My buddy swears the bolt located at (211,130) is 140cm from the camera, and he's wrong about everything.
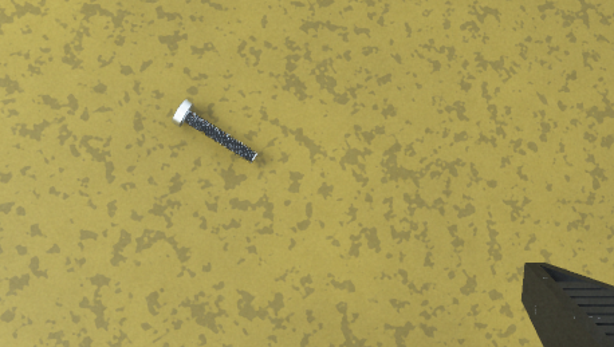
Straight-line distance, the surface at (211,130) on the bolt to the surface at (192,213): 2.3cm.
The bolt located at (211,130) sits 24cm from the camera.
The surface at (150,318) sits 22.7cm from the camera.
